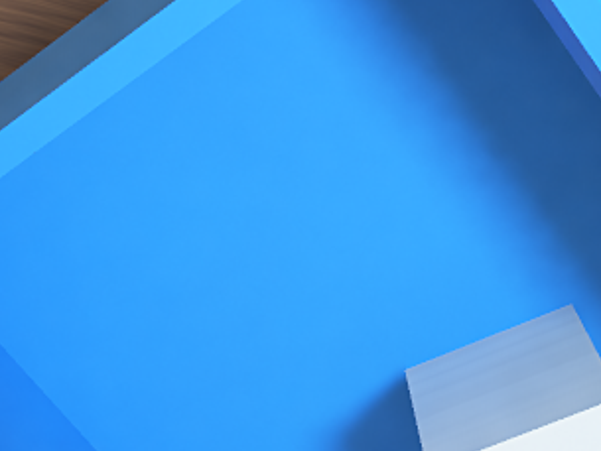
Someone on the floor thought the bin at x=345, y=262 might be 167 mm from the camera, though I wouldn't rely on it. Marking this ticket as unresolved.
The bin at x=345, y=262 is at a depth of 271 mm.
